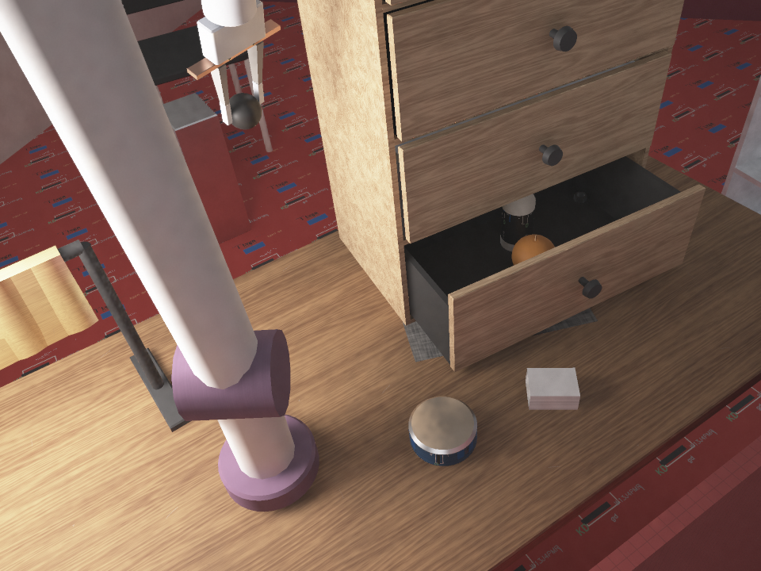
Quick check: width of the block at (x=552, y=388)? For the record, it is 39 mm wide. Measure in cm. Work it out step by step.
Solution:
Actual size: about 3.9 cm (your figure)
Answer: 3.9 cm
